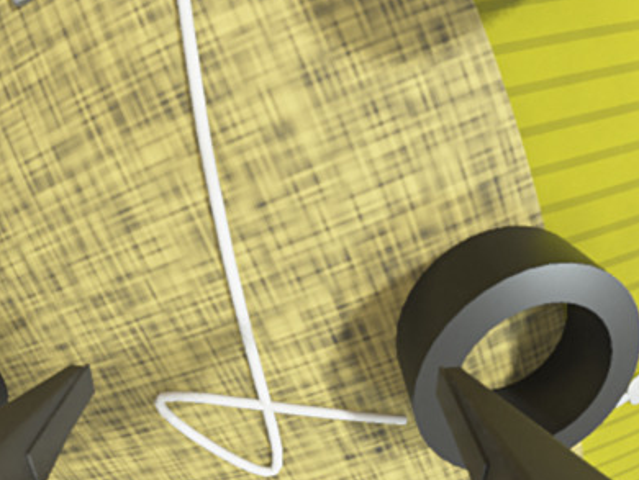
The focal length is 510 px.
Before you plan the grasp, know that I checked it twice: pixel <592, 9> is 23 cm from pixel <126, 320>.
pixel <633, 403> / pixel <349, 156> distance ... 21 cm
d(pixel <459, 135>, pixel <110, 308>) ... 16 cm
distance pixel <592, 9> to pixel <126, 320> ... 23 cm
